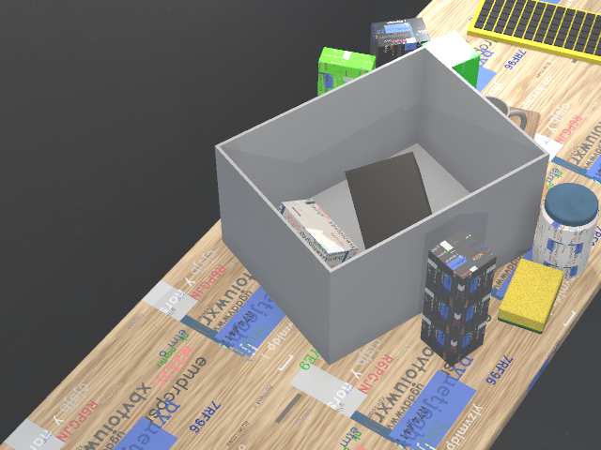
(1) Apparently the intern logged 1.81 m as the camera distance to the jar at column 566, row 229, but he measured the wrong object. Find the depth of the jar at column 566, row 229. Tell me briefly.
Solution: 2.02 m or so.
